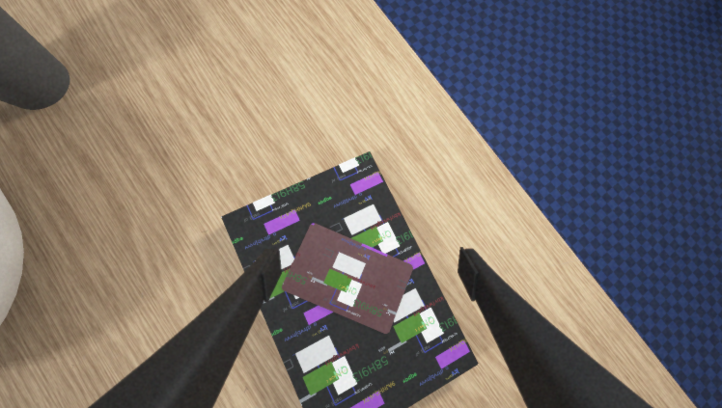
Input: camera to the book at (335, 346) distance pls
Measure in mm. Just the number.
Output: 228
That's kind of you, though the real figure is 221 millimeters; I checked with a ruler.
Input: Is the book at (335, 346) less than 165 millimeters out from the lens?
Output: no
